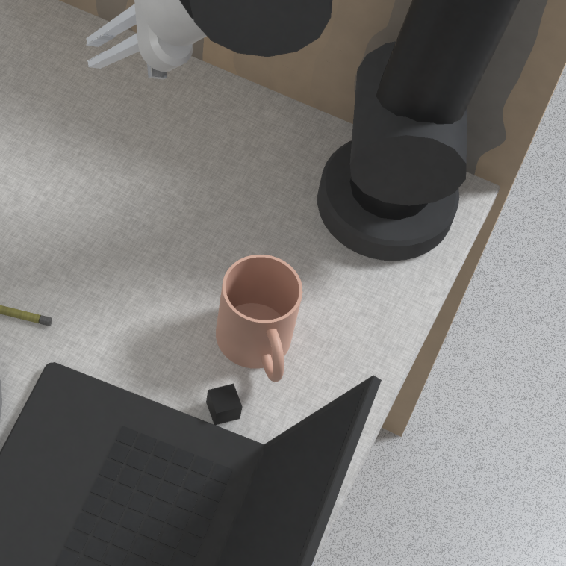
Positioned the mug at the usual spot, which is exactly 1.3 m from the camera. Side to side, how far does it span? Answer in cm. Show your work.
Depth = 130.0 cm (your figure)
Edges: (219, 306), (295, 324)
Apparent size = sqrt((295 - 219)**2 + (324 - 306)**2) = 78 px
Focal length ~ 1350 px
Real size = depth * apparent size / focal length = 130.0 * 78 / 1350 = 7.5 cm
